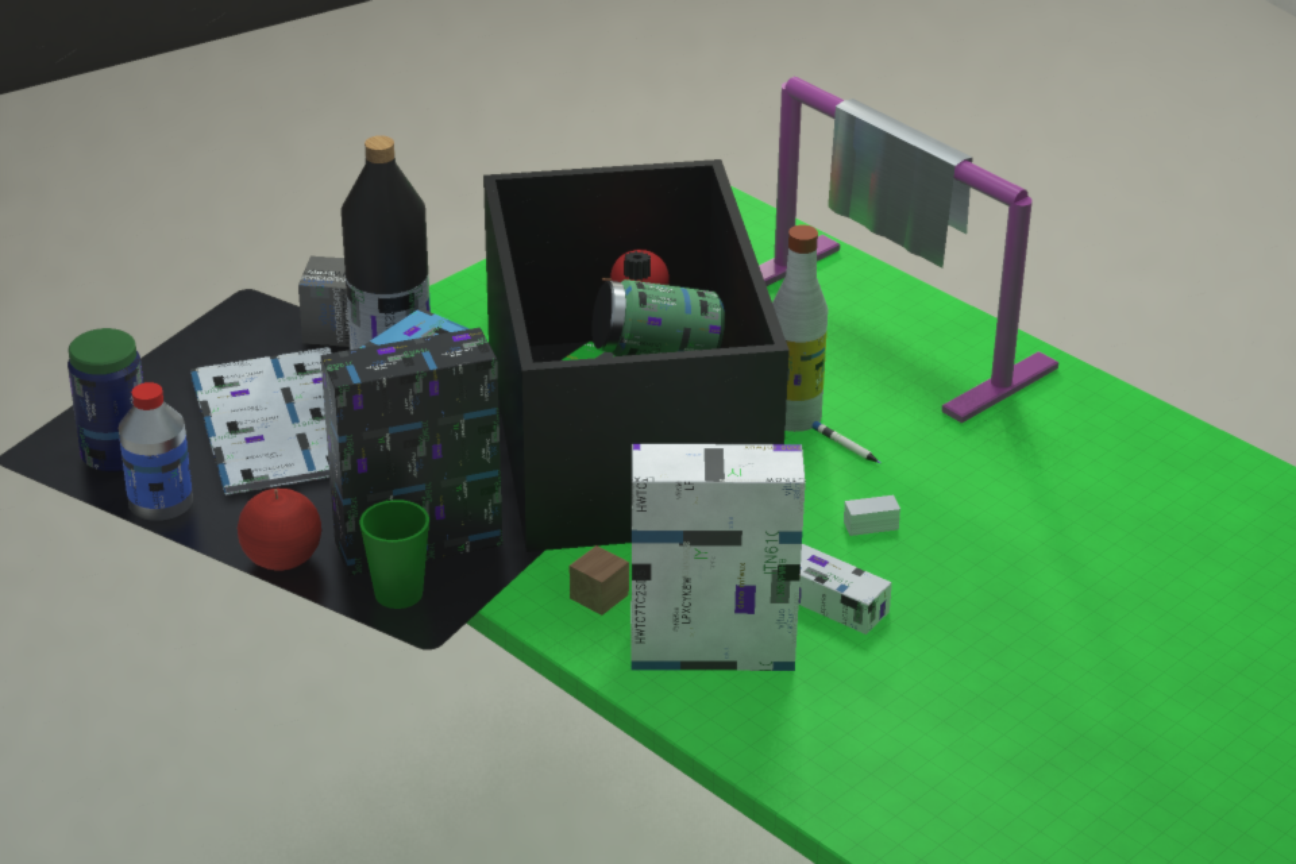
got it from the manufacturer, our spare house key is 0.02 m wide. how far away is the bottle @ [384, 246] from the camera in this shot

2.64 m

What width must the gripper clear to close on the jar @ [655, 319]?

0.07 m

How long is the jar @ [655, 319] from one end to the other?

0.13 m

